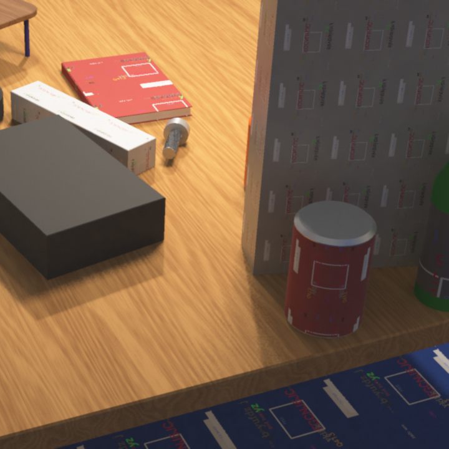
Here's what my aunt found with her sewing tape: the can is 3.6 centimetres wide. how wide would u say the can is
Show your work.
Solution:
Physical size = 3.6 cm, as given
There's nothing to calculate: the width is 3.6 cm.
